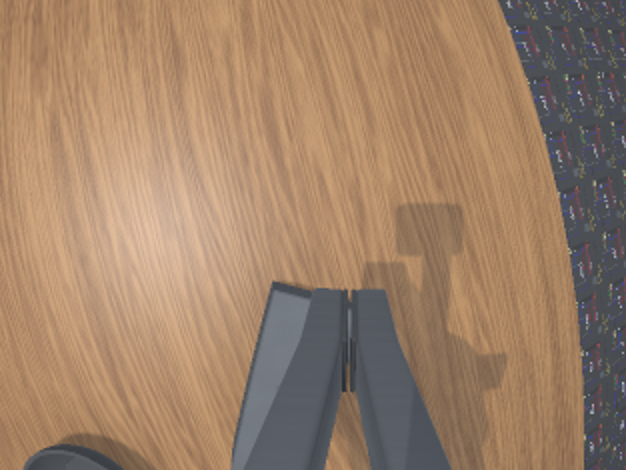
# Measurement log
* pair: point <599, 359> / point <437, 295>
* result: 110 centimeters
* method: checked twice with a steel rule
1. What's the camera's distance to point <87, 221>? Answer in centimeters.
18.1 cm
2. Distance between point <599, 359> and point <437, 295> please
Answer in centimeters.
110 cm
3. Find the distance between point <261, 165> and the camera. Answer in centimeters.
19.2 cm
